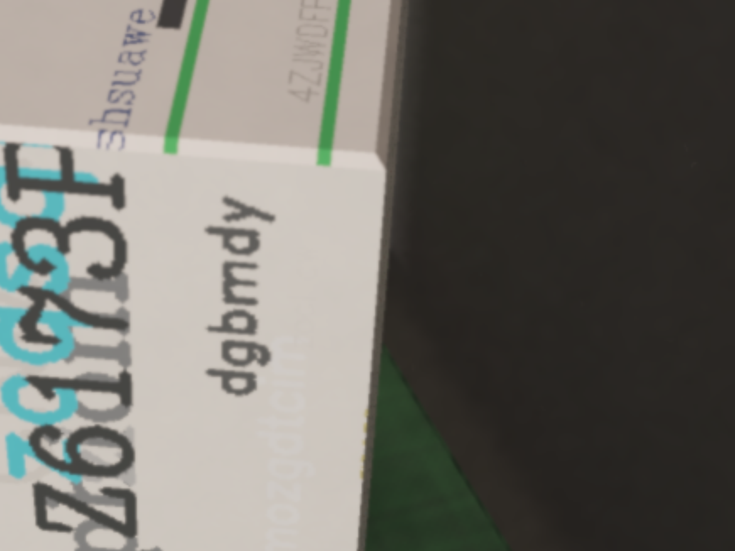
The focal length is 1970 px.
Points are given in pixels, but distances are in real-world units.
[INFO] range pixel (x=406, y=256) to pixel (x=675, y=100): 14 cm
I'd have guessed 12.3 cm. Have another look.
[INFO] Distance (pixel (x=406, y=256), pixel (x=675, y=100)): 14 cm
